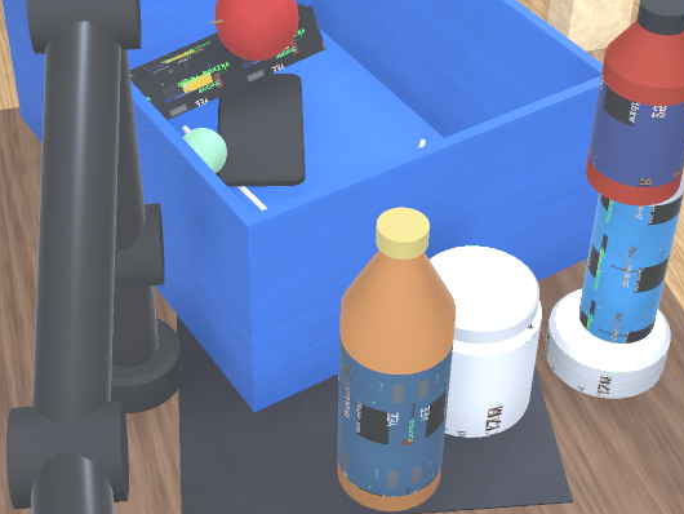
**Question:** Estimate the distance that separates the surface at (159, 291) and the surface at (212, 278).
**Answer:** roughly 12.3 centimetres

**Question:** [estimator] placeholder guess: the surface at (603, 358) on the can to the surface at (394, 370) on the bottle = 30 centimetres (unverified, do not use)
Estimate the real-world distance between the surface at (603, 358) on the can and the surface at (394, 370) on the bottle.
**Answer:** Around 20.9 centimetres.

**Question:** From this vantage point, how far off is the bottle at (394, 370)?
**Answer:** Approximately 83.7 centimetres.

